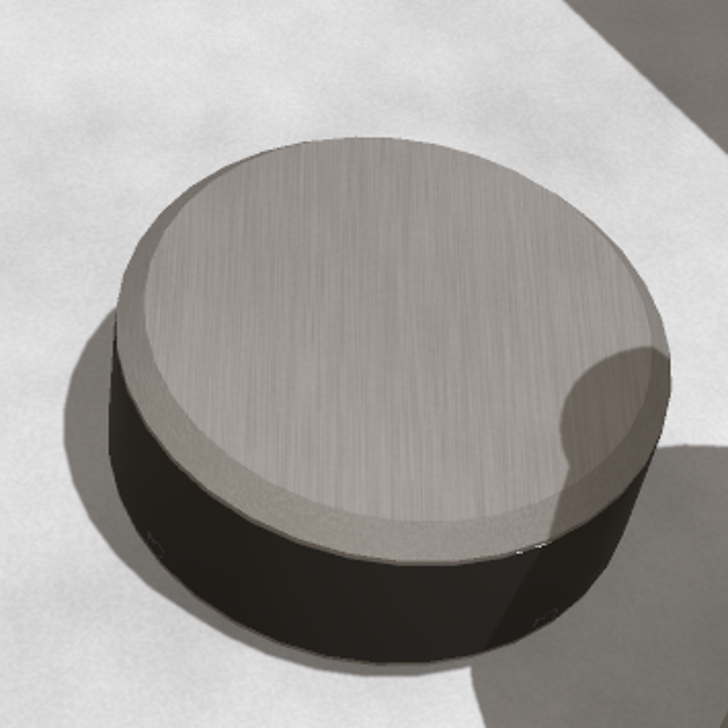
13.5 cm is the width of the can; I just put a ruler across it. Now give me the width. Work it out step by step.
Actual span = 13.5 cm (your figure)
Answer: 13.5 cm
